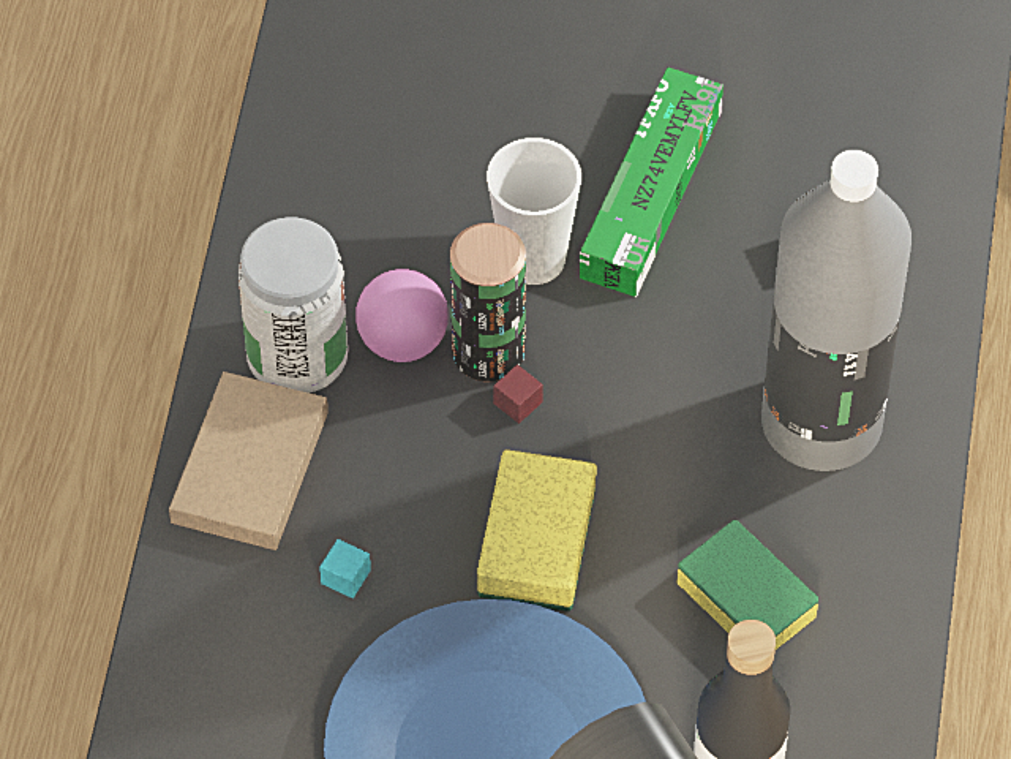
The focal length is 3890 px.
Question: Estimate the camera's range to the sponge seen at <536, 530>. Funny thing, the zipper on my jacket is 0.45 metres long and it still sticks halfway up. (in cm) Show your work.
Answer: True span ≈ 6.9 cm
Endpoints: (489, 520), (585, 539)
Span in pixels = √((585 - 489)² + (539 - 520)²) = 98 px
Distance = focal length · true span / span in pixels = 3890 · 6.9 / 98 = 273.9 cm
